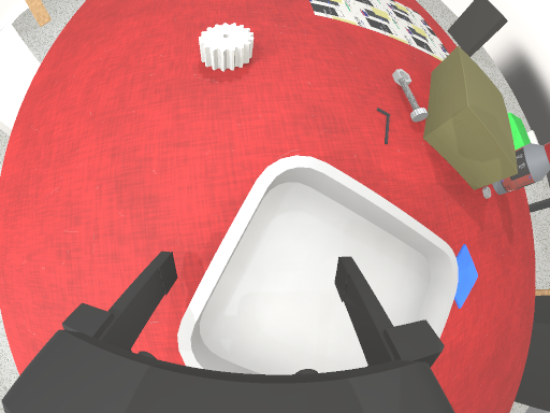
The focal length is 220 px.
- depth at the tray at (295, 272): 5 inches.
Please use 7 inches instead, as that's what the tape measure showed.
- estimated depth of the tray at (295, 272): 7 inches.
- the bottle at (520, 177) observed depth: 8 inches.
